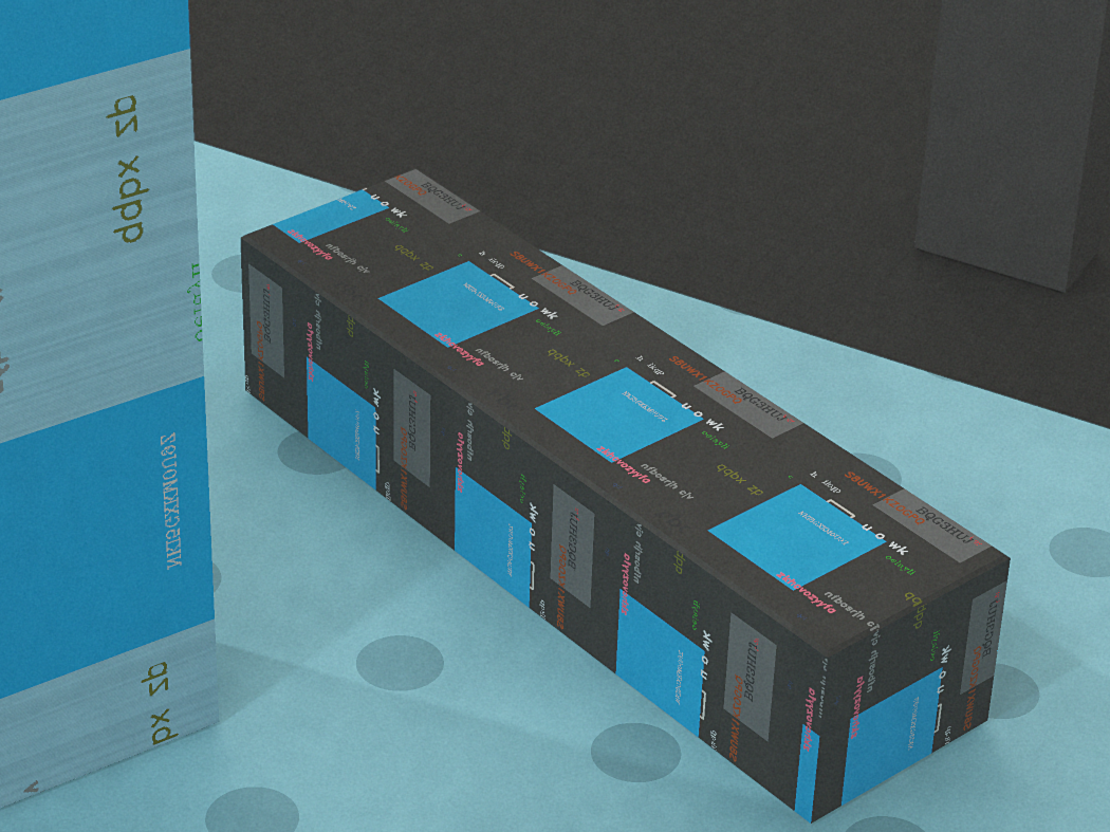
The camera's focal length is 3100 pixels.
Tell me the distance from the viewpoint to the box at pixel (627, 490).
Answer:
58.1 centimeters.
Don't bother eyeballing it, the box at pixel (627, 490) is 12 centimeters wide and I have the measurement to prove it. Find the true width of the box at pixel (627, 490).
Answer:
12 centimeters.
